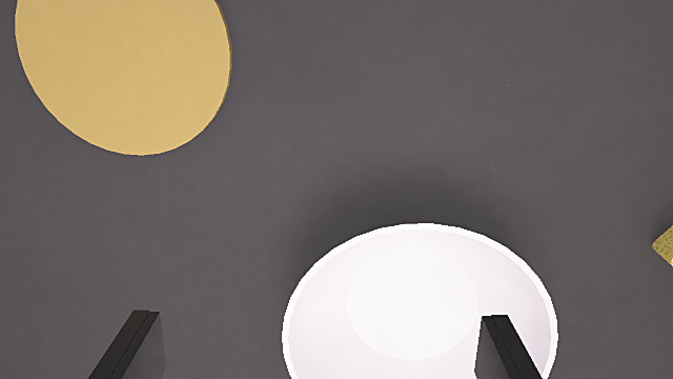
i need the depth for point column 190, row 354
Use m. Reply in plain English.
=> Roughly 0.301 meters from the viewpoint.
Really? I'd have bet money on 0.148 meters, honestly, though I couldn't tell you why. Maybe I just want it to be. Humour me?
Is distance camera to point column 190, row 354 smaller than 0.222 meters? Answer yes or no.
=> No.
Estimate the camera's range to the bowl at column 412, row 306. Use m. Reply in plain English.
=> Roughly 0.275 meters.
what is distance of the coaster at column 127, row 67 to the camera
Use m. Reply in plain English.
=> That's 0.237 meters.
